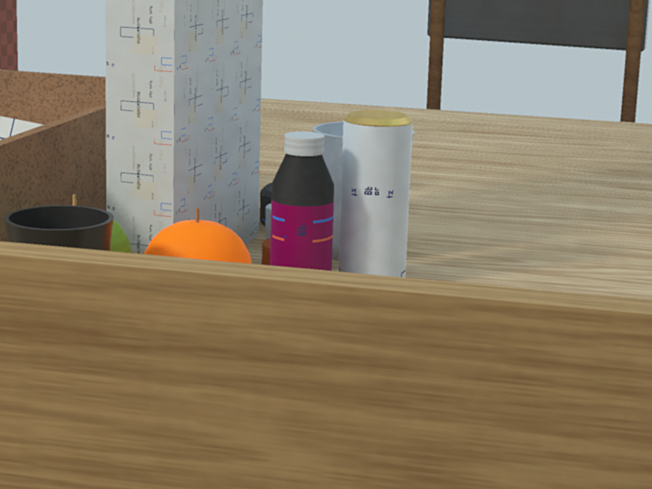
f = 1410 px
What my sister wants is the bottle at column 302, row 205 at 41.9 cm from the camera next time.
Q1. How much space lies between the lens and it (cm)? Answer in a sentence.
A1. Along the camera's viewing axis, the bottle at column 302, row 205 is 104.3 centimetres out.

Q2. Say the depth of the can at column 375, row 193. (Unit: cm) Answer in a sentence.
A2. Along the camera's viewing axis, the can at column 375, row 193 is 107 centimetres out.

